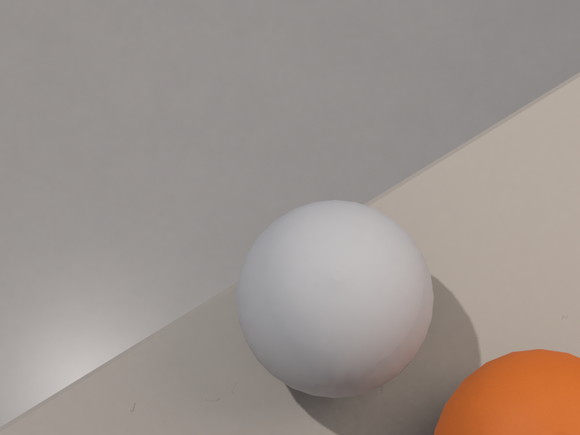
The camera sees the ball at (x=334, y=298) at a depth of 0.39 m.
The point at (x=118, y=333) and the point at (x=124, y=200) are 0.14 m apart.
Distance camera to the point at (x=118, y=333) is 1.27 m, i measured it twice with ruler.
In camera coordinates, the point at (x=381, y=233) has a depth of 0.42 m.
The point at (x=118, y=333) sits 1.27 m from the camera.
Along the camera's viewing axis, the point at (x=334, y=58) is 1.35 m out.
